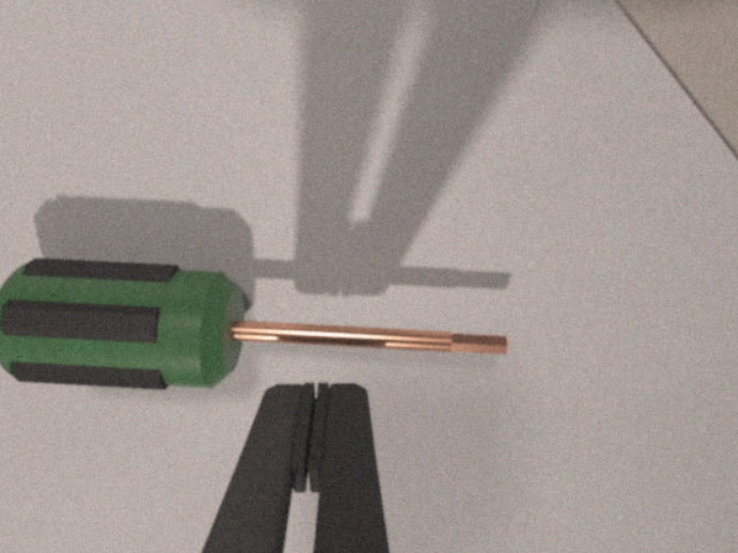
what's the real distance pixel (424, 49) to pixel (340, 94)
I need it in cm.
about 1.5 centimeters
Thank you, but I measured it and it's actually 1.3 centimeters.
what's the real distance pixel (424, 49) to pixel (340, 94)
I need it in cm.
1.3 centimeters
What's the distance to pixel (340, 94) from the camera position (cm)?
about 7.7 centimeters
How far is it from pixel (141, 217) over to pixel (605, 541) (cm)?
about 12 centimeters
